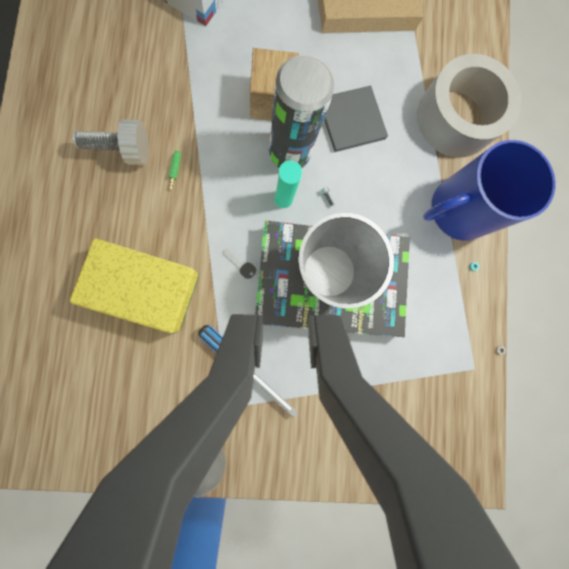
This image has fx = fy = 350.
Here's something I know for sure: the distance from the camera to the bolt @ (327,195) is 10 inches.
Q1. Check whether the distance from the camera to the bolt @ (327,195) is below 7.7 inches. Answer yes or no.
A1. No

